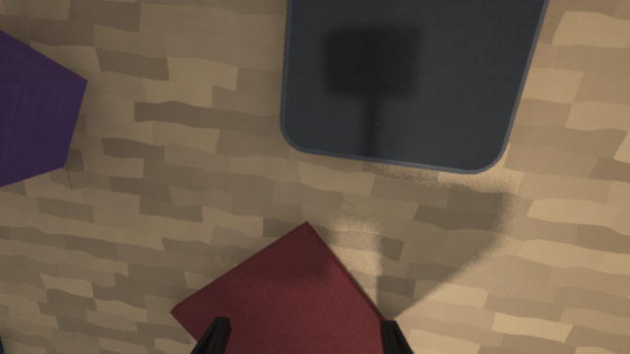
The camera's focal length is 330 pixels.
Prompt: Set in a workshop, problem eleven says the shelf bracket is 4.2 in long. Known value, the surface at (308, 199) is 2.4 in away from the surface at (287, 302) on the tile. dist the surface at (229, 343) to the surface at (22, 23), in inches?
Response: 8 in

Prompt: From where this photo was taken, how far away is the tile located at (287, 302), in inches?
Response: 7.2 in

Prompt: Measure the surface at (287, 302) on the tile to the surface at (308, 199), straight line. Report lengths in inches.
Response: 2.4 in

